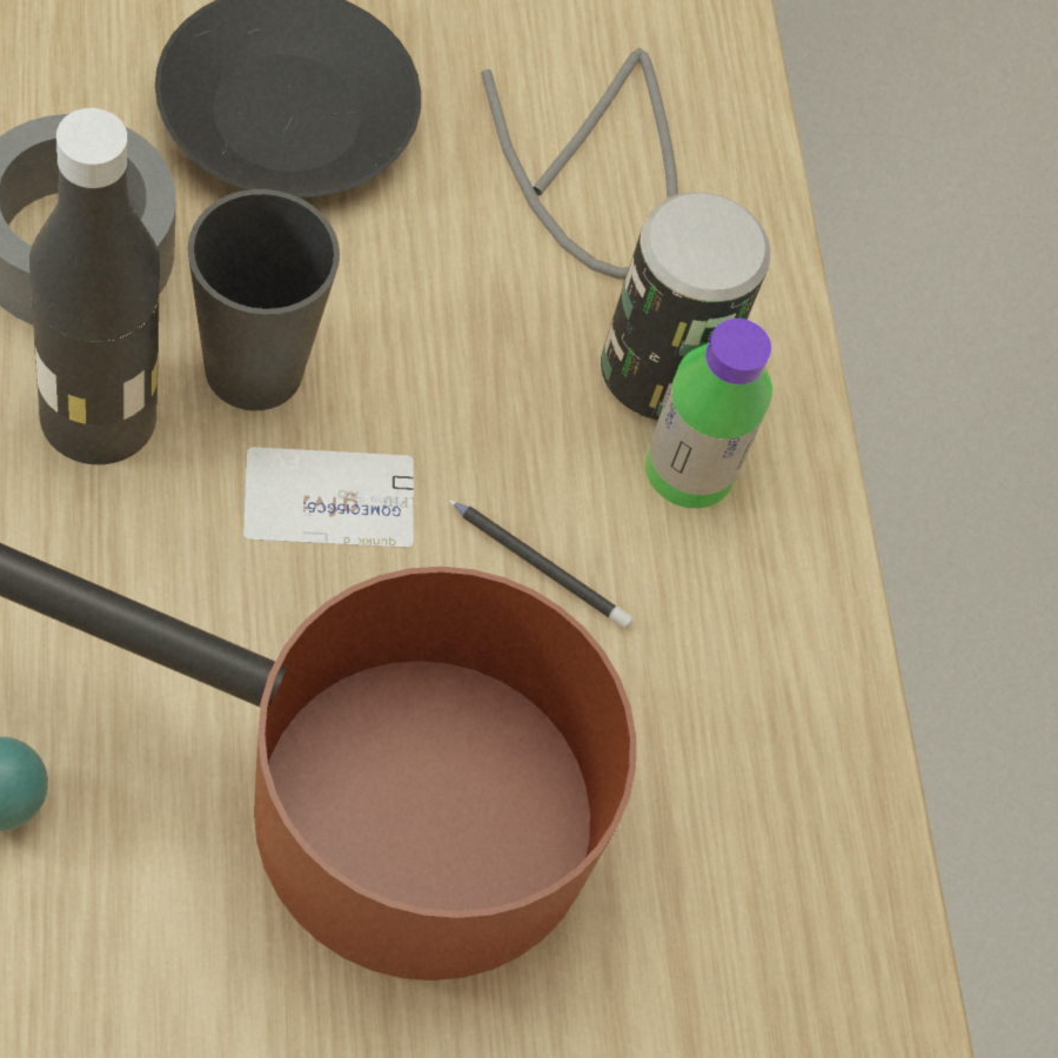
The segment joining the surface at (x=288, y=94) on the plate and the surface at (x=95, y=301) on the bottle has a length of 0.294 m.
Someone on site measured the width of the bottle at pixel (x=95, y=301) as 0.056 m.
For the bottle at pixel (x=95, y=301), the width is 0.056 m.
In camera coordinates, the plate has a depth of 1.269 m.
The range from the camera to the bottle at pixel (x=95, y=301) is 1.03 m.
